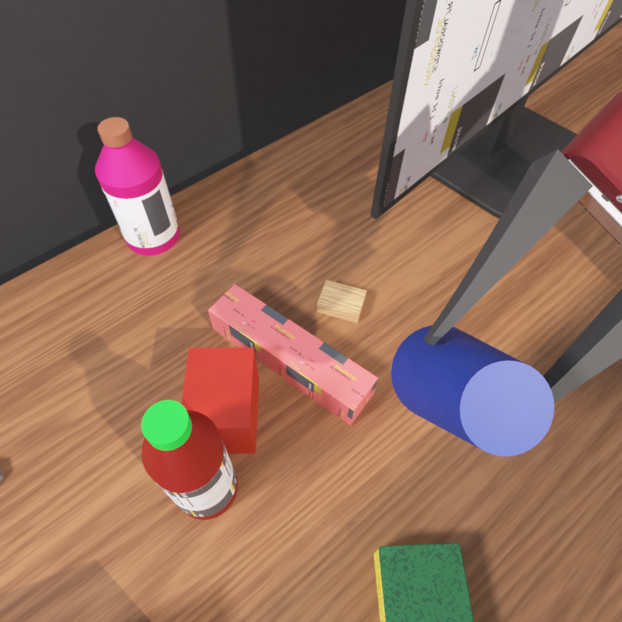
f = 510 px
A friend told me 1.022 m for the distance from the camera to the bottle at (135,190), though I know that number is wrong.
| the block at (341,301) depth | 0.569 m. |
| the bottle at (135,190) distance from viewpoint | 0.535 m. |
